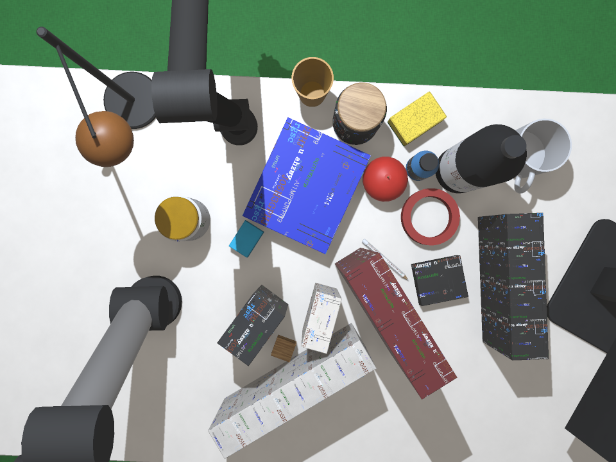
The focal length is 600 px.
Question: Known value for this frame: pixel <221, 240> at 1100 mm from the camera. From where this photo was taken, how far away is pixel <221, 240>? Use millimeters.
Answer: 1100 mm

